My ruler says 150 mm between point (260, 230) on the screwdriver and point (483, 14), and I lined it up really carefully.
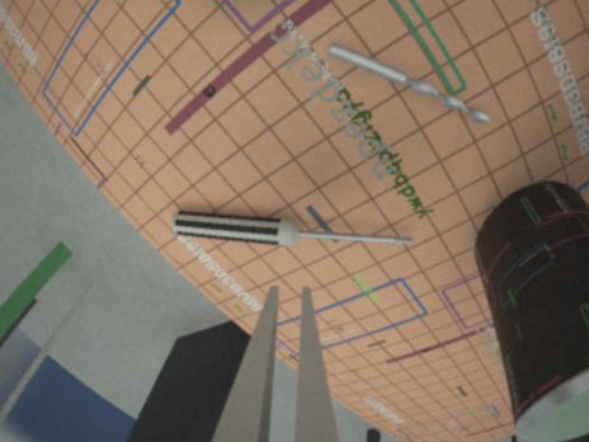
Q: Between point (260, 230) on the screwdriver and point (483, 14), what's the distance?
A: 150 mm.
